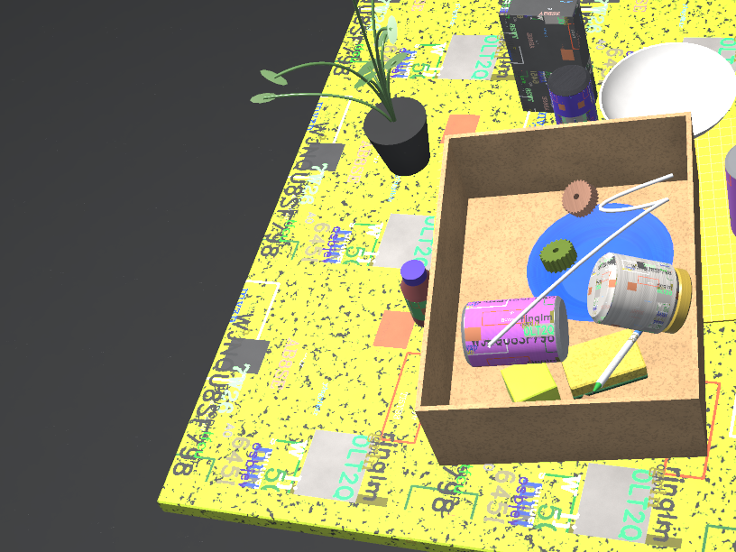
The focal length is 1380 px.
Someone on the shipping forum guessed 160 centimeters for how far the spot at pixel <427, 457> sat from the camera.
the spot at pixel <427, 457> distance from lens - 159 centimeters.
